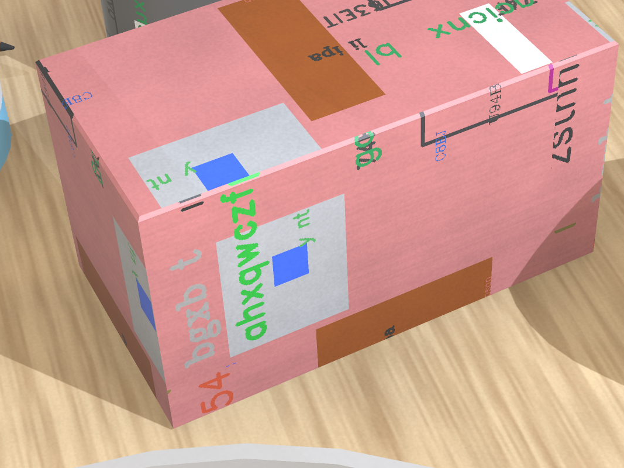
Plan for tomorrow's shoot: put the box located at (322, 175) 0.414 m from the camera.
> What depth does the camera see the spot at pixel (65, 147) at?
around 0.352 m
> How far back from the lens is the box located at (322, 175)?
around 0.323 m
